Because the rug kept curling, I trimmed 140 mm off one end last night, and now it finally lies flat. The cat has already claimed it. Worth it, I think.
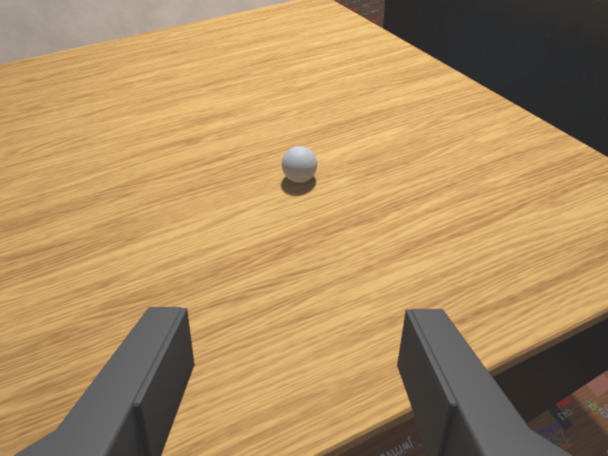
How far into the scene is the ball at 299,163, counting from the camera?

Roughly 370 mm.

